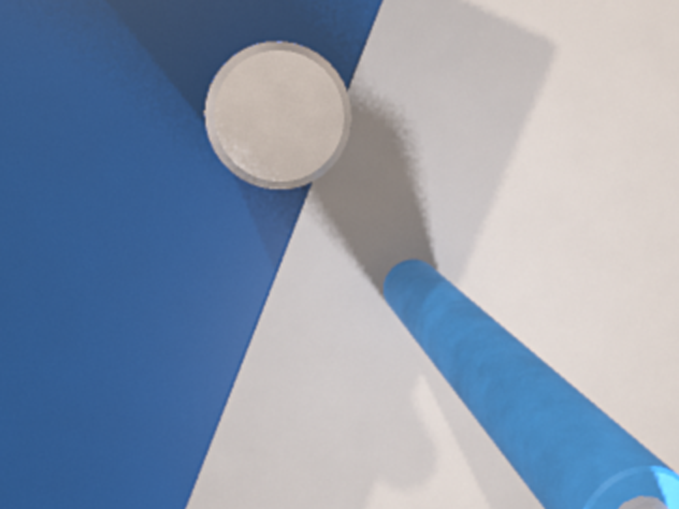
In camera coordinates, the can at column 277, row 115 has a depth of 367 millimetres.
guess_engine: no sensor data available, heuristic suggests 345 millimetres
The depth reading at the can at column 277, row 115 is 367 millimetres.
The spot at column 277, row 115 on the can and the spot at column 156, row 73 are 138 millimetres apart.
